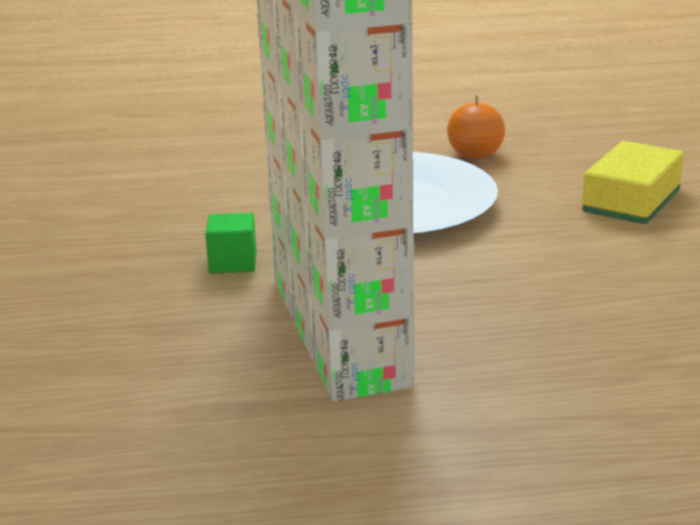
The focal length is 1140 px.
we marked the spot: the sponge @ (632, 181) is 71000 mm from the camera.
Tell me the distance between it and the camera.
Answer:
That 71000 mm doesn't fit this picture. I'd estimate 1028 mm.
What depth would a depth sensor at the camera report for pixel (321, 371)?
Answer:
approximately 811 mm
